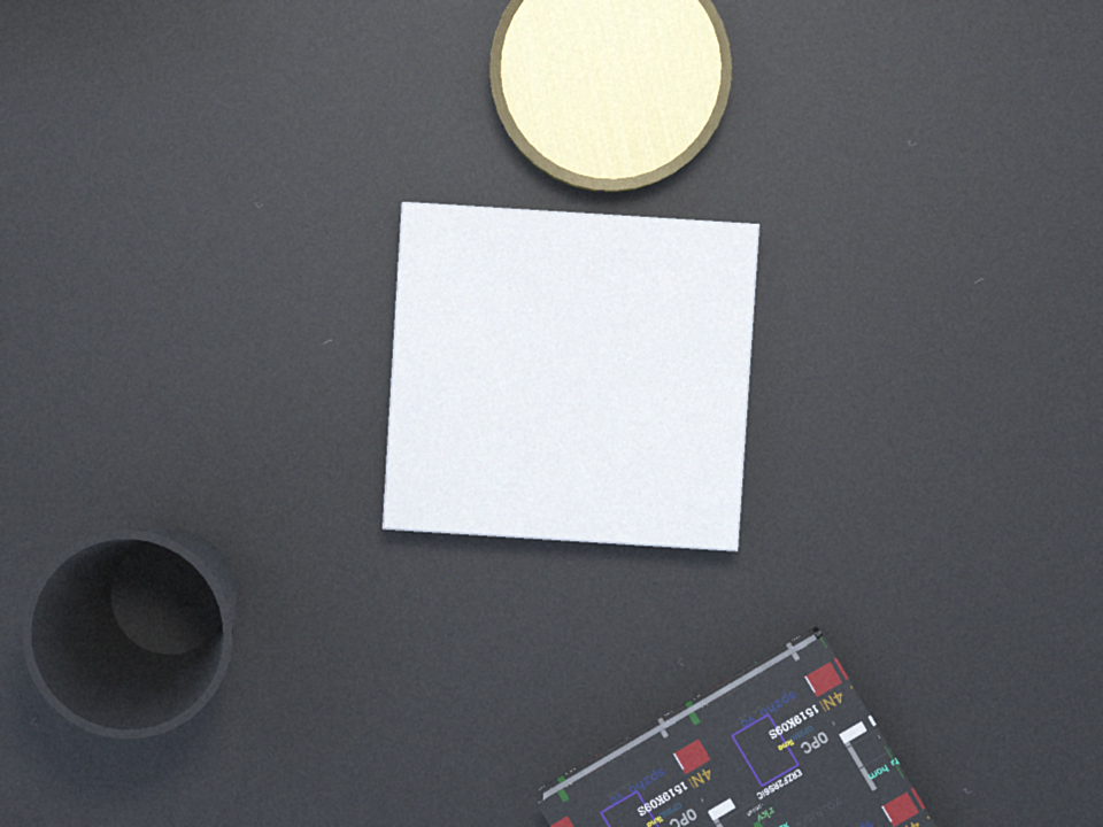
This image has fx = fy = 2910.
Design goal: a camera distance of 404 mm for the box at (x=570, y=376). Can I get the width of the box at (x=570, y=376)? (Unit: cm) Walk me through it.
Depth: about 103.0 cm
Endpoints: (391, 365), (748, 387)
Size in pixels = sqrt((748 - 391)^2 + (387 - 365)^2) = 358 px
Real size = depth * size in pixels / focal length = 103.0 * 358 / 2910 = 12.7 cm
